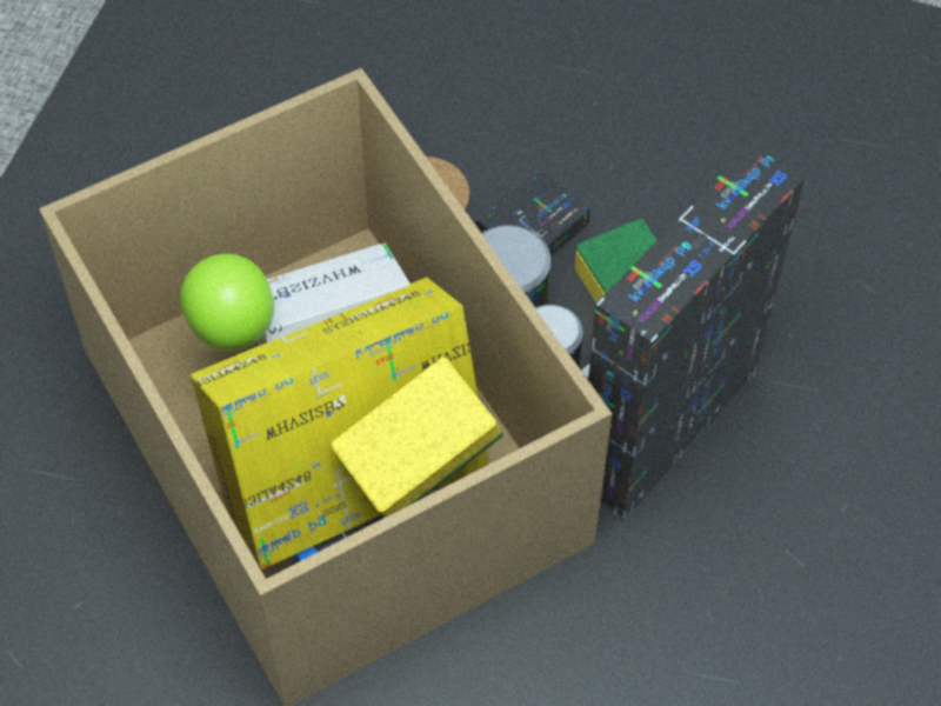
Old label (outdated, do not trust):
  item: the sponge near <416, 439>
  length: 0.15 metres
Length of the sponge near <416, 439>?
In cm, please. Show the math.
Depth ≈ 144.2 cm
Endpoints: (359, 483), (475, 395)
Size in the image = √((475 − 359)² + (483 − 395)²) = 146 px
Focal length ≈ 1850 px
Physical size = depth × size in the image / focal length = 144.2 × 146 / 1850 = 11.4 cm
